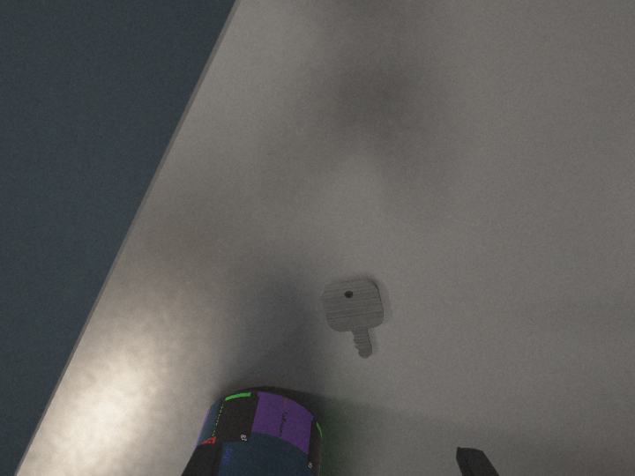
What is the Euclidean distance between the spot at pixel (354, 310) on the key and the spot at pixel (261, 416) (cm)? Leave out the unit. 7.2
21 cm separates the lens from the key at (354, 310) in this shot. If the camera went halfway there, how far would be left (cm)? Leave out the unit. 10.5
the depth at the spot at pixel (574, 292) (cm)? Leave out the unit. 19.9
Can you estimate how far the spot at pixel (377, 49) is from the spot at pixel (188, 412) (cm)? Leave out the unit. 21.5
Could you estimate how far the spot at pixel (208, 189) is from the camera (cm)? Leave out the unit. 18.8
